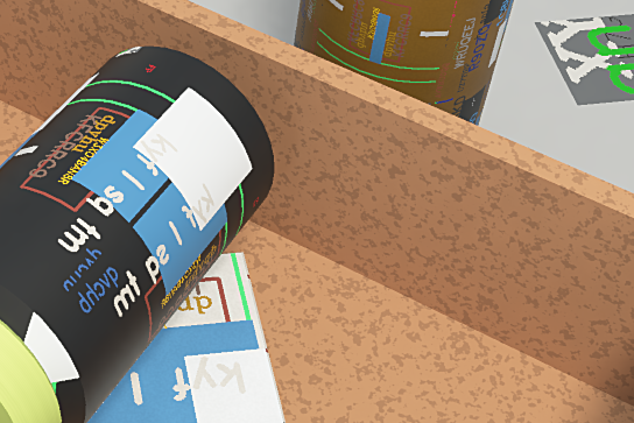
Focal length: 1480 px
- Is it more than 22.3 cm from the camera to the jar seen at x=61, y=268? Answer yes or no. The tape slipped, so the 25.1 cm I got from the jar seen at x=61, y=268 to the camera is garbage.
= yes
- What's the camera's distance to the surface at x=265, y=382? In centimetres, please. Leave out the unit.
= 40.9
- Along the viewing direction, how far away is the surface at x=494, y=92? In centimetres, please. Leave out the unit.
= 54.5
